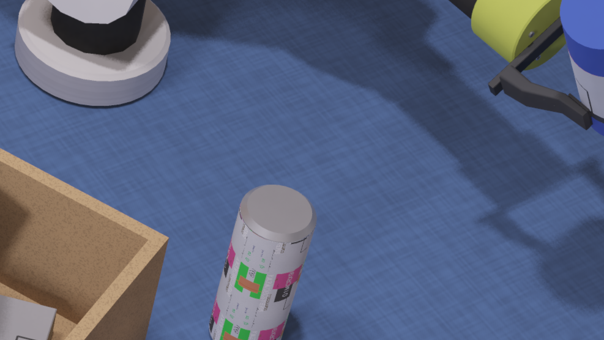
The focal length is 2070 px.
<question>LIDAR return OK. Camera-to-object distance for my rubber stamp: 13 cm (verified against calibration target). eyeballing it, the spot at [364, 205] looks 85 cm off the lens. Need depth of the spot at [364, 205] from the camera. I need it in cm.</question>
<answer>about 161 cm</answer>
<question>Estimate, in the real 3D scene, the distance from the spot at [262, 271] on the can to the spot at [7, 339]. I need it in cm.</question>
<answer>about 18 cm</answer>
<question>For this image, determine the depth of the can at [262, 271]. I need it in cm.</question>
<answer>about 141 cm</answer>
